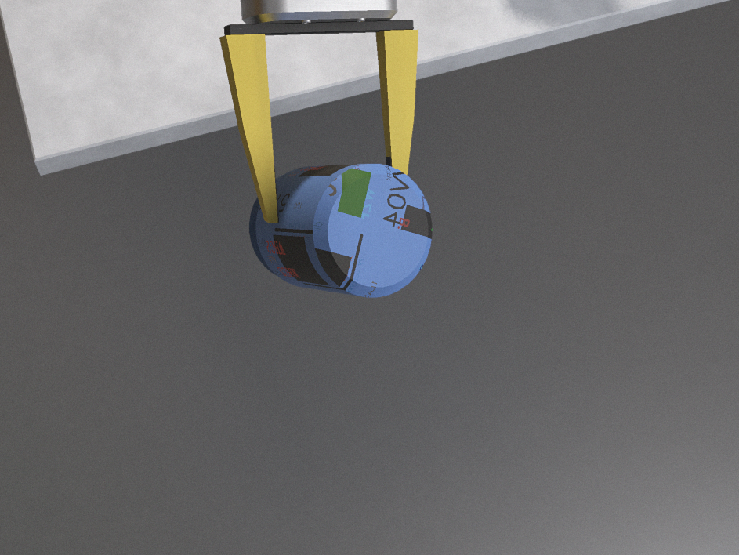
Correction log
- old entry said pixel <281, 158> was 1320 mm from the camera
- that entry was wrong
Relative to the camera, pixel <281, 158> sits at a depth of 2205 mm.
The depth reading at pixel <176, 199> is 2171 mm.
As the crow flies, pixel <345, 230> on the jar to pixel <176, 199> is 1492 mm.
